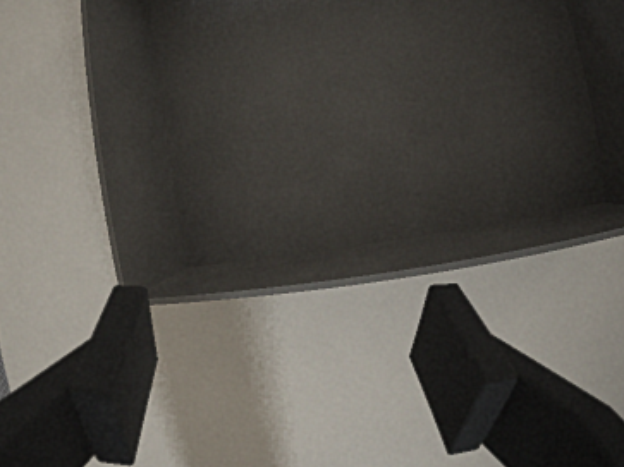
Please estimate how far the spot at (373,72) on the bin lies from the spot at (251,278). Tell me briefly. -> They're about 5 inches apart.
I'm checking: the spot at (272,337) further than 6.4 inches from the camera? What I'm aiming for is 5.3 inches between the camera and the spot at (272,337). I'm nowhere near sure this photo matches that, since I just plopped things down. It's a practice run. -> Yep
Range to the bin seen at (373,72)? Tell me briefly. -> It's roughly 8.7 inches from the lens.
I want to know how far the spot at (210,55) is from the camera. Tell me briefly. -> Around 9 inches.
